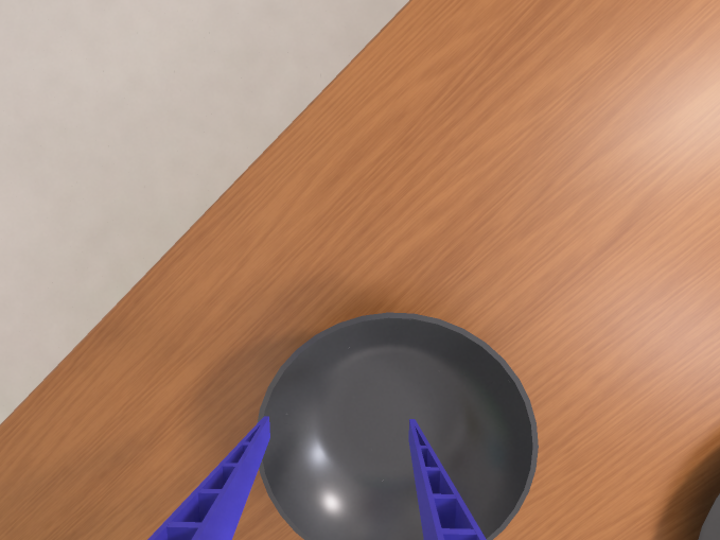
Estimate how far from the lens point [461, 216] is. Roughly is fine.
approx. 9in
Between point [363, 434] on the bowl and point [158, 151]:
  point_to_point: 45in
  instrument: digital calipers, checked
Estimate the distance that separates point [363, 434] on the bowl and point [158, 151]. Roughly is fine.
45in
